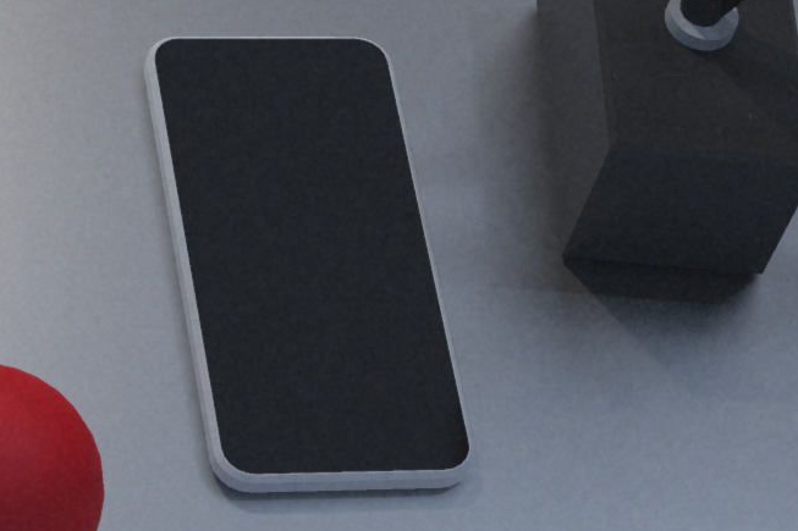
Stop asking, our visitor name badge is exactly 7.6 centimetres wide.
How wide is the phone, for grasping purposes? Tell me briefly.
7.7 centimetres

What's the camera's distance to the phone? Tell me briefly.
Looks like 114.5 centimetres.

